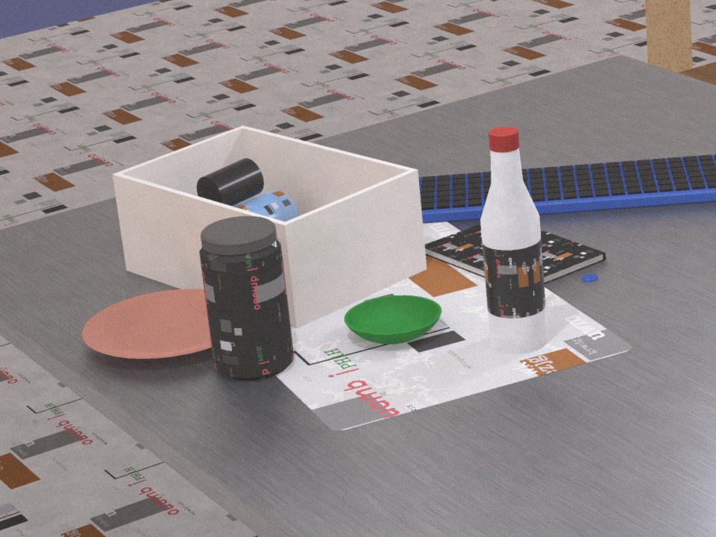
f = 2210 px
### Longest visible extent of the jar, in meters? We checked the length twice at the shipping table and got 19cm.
Along its longest axis, the jar measures 0.19 m.

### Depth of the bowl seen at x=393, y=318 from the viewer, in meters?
In camera coordinates, the bowl seen at x=393, y=318 has a depth of 2.68 m.

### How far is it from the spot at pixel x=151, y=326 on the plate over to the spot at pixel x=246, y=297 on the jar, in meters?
The 3D distance between the spot at pixel x=151, y=326 on the plate and the spot at pixel x=246, y=297 on the jar comes to 0.25 m.

